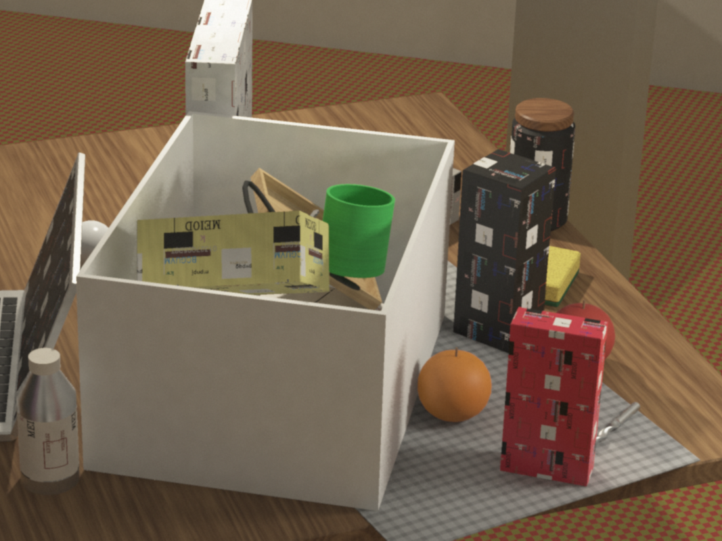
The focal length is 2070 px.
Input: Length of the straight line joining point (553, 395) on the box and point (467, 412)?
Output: Measured point to point, point (553, 395) on the box and point (467, 412) are 0.4 ft apart.
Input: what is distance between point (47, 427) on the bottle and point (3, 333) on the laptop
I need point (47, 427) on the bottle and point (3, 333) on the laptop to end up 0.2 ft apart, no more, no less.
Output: The straight-line distance between point (47, 427) on the bottle and point (3, 333) on the laptop is 1 ft.
